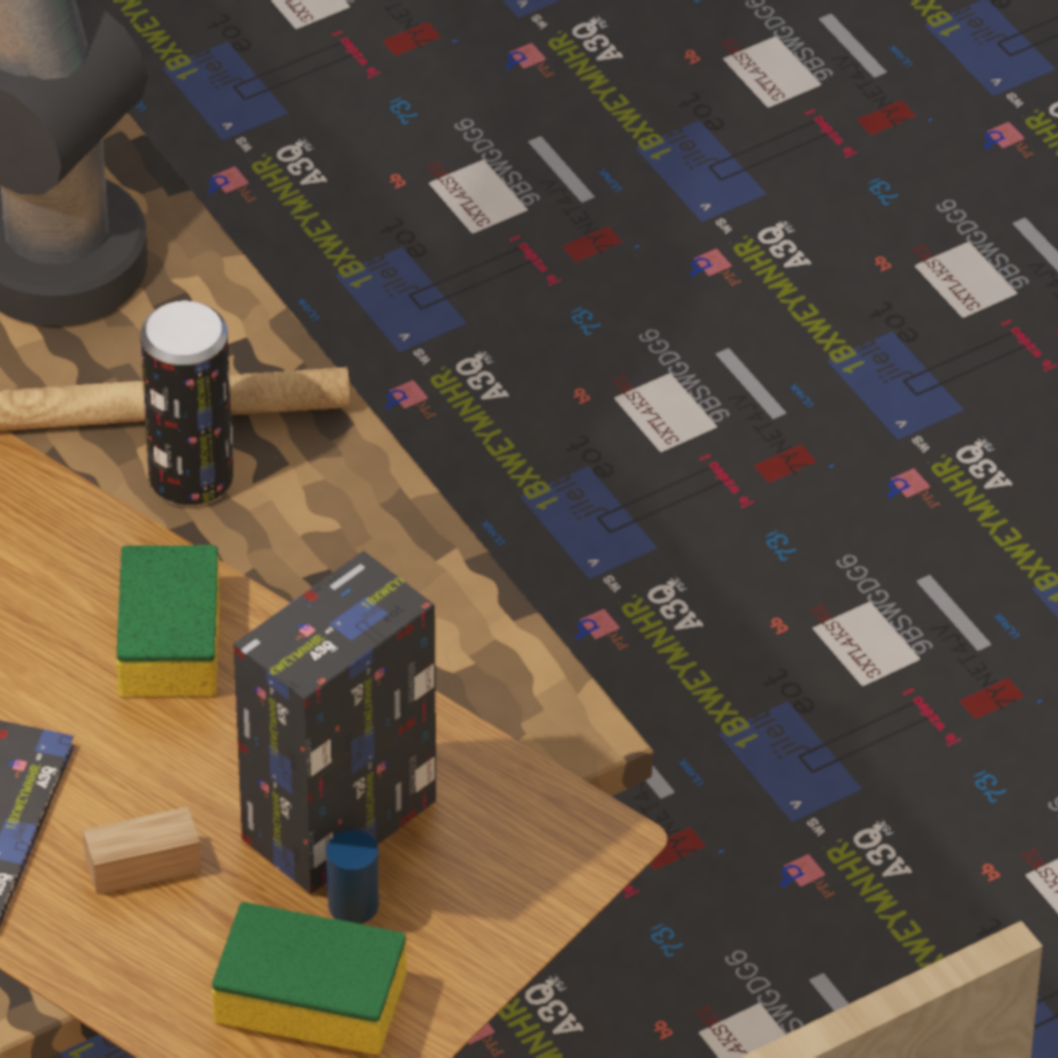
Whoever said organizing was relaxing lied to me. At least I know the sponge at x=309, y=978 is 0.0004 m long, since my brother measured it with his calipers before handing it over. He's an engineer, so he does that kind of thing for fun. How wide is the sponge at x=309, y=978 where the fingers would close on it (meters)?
roughly 0.07 m
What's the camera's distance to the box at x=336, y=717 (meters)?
roughly 3.59 m
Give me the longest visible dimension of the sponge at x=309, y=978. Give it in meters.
About 0.1 m, going by the photo. Is 0.0004 m a typo?
